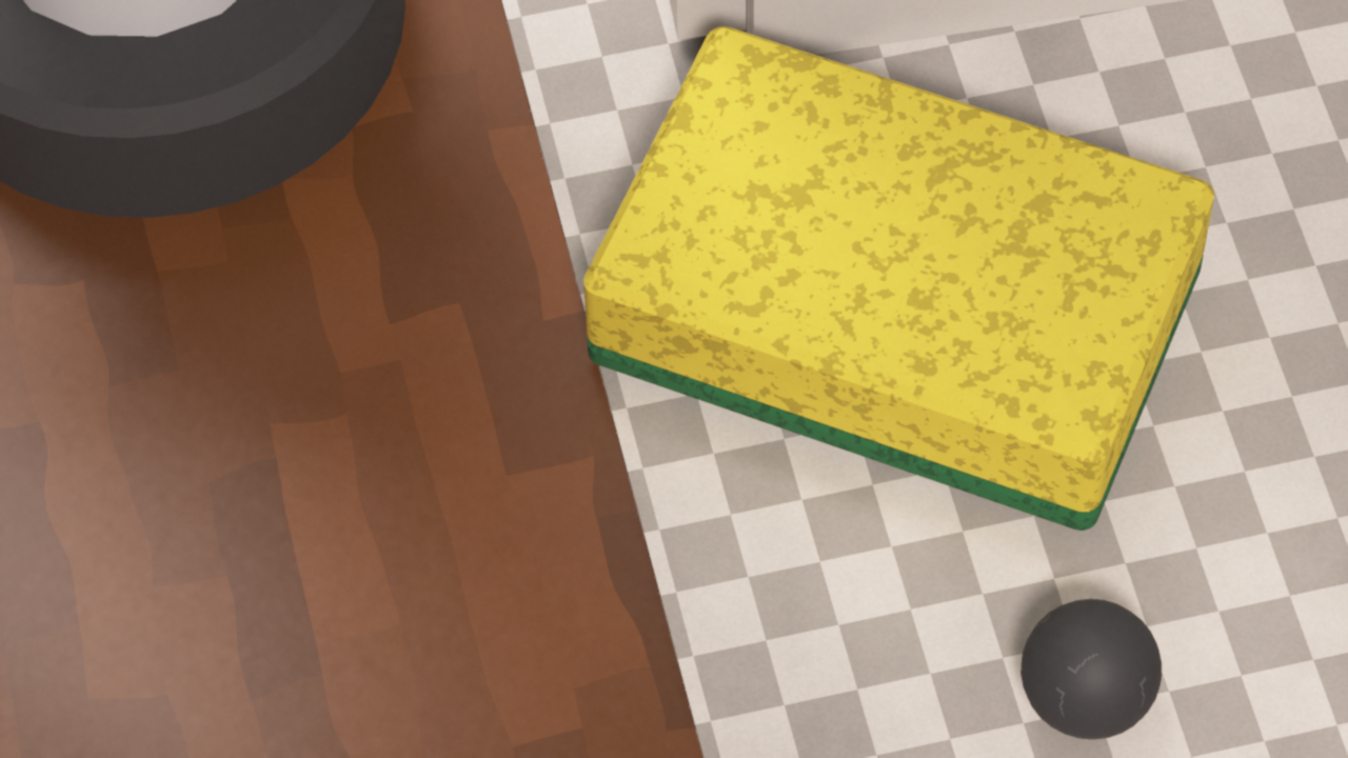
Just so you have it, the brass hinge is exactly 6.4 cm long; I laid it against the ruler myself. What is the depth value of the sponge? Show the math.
Actual span ≈ 10.6 cm
Opposite edges: (633, 180), (1161, 363)
Span in the image = √((1161 − 633)² + (363 − 180)²) = 559 px
Focal length ≈ 3950 px
Depth = focal length × actual span / span in the image = 3950 × 10.6 / 559 = 74.9 cm
